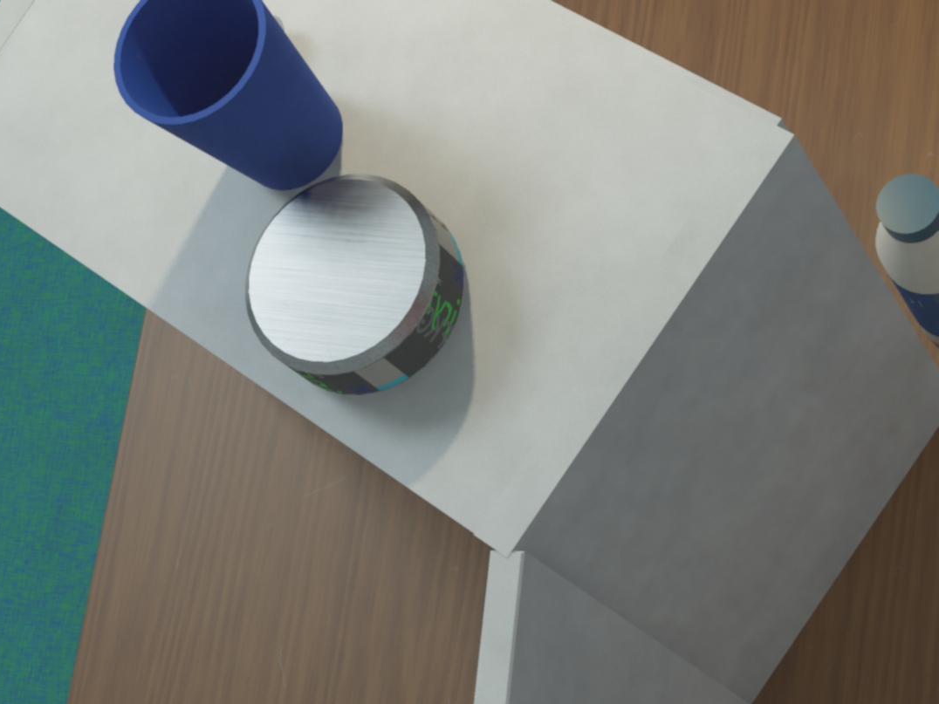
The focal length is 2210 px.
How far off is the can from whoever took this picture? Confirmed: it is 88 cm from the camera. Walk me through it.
Distance from the camera = 88.0 cm (from the question)
No estimate is needed, so the answer is 88.0 cm.
